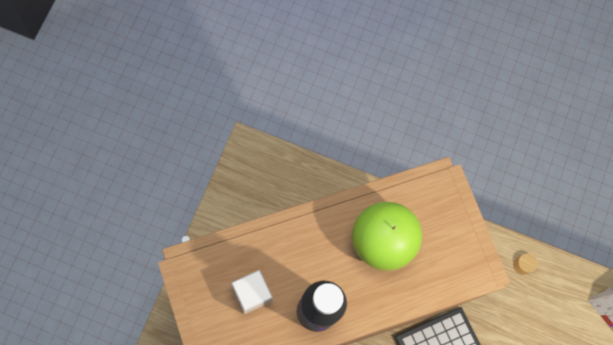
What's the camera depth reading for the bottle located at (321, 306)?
693 mm.
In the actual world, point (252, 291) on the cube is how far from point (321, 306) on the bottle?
115 mm.
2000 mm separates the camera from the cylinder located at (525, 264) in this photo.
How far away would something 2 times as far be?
4000 mm.
